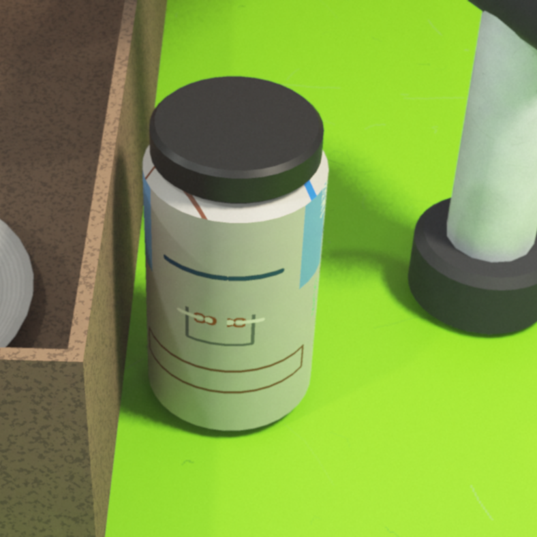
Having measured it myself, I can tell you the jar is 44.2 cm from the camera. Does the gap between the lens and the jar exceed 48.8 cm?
nope
